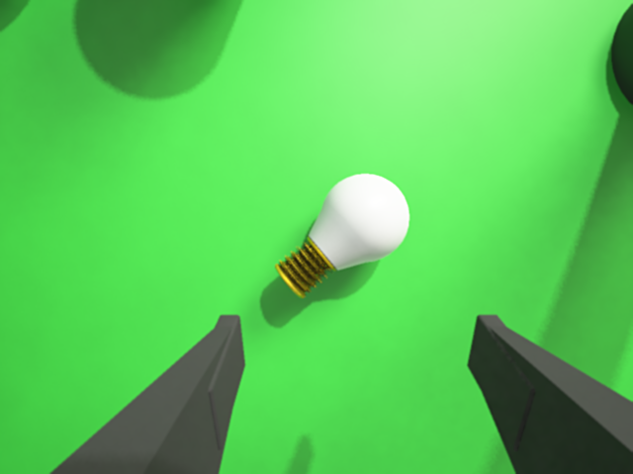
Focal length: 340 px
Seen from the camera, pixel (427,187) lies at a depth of 22.1 cm.
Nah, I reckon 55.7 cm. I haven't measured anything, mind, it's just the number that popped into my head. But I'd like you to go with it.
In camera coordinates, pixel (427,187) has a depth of 22.1 cm.
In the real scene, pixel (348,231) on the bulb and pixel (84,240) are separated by 16.5 cm, point to point.
